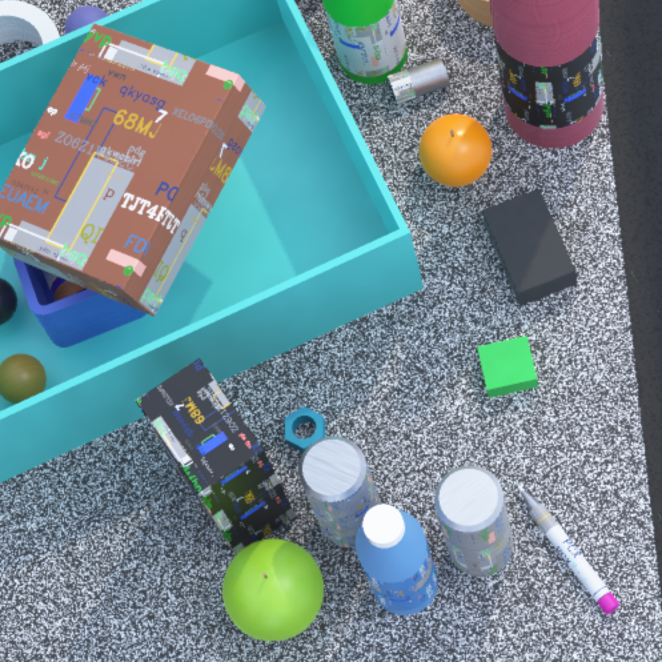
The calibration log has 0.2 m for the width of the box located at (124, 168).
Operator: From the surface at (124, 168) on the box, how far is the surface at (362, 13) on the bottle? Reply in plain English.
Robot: It comes to 0.31 m.
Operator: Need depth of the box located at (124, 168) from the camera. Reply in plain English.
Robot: Depth: 2.39 m.
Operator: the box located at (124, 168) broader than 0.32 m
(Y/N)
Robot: N
